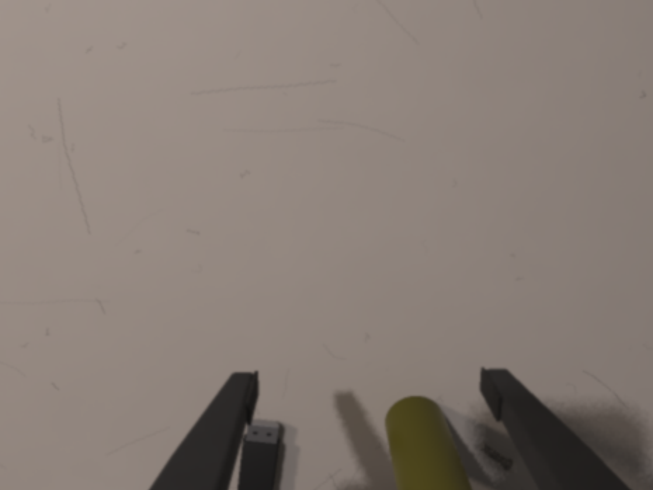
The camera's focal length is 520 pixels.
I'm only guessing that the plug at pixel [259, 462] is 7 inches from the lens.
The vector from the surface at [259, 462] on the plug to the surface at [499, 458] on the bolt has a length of 4.4 inches.
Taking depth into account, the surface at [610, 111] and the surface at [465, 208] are 2.6 inches apart.
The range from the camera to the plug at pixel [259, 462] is 9.4 inches.
